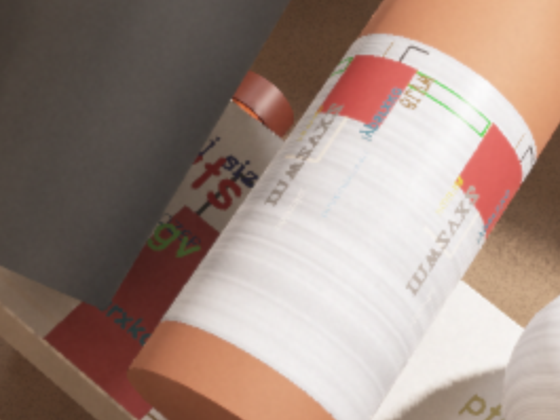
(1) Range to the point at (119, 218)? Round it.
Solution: 45 cm
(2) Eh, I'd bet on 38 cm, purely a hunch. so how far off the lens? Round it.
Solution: 45 cm
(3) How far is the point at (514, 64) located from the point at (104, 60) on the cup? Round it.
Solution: 11 cm
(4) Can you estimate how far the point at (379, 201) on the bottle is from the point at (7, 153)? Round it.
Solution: 10 cm
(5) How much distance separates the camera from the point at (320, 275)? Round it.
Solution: 42 cm
